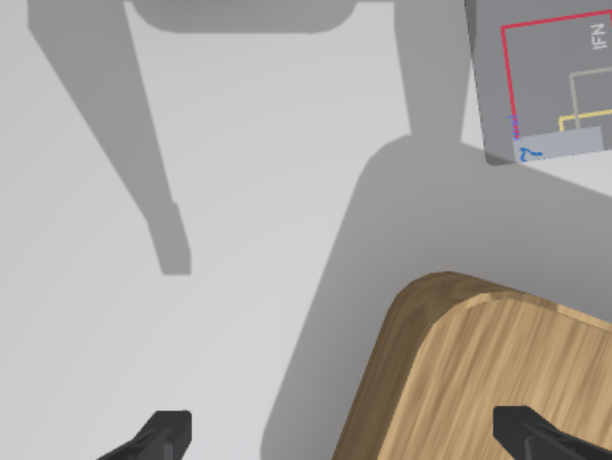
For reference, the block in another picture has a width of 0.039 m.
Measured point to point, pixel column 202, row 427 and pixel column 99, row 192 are 0.098 m apart.
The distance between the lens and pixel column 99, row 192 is 0.179 m.
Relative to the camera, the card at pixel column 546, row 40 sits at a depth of 0.173 m.
